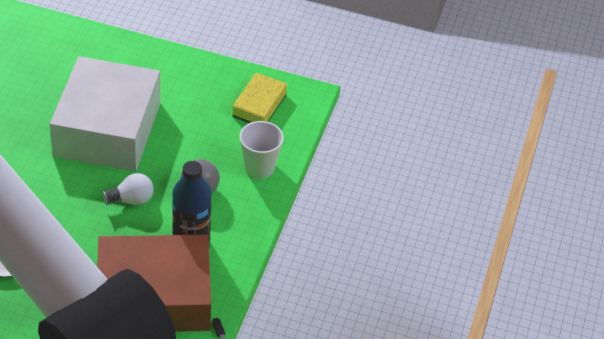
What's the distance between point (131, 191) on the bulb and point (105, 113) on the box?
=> Around 16 centimeters, point to point.
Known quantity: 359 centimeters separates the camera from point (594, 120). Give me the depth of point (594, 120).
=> I'll go with the given 359 centimeters.
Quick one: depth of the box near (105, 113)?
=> 242 centimeters from the camera.
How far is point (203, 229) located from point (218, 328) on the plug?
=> Straight line: 17 centimeters.
